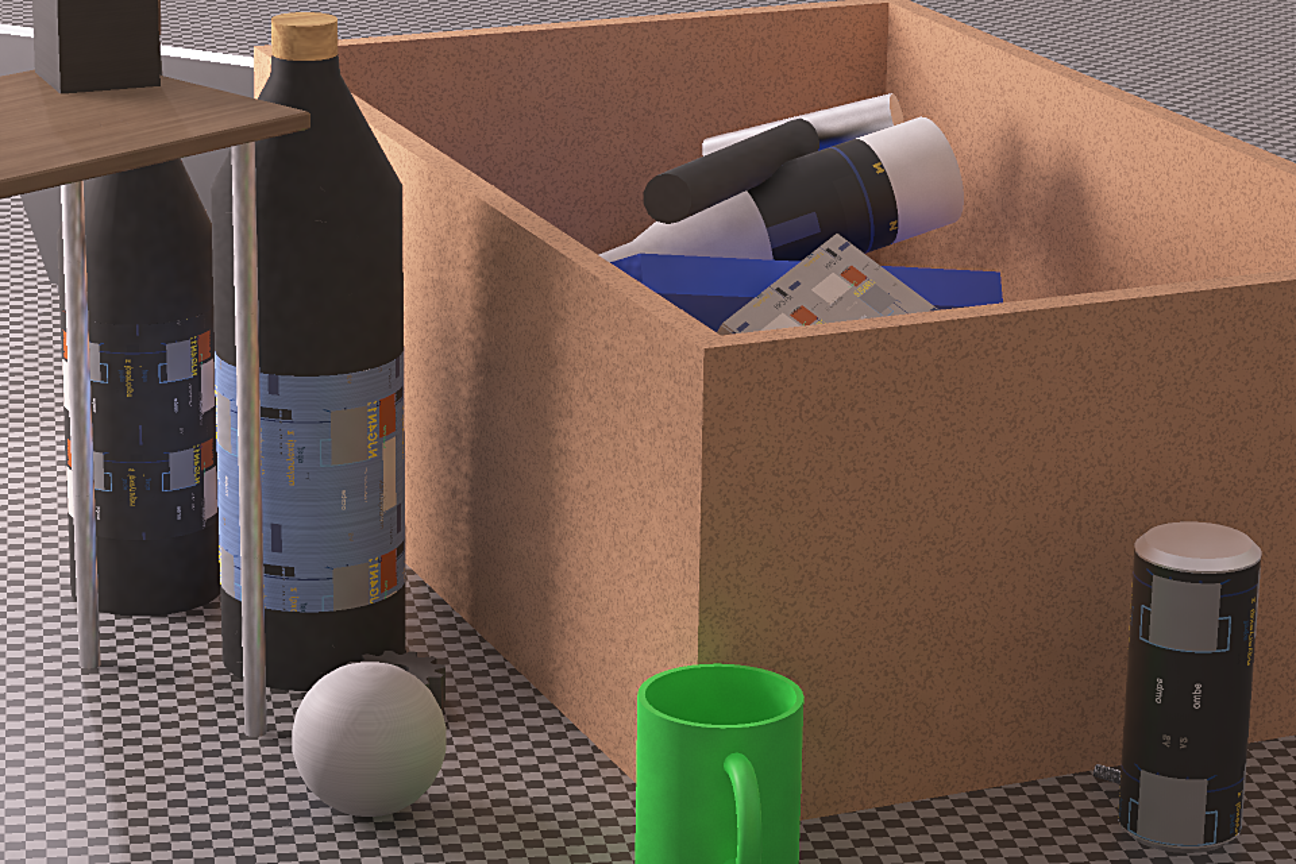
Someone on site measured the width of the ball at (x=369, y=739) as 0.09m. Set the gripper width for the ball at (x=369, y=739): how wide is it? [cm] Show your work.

Actual size ~ 9.0 cm (from the question)
No estimate is needed, so the answer is 9.0 cm.
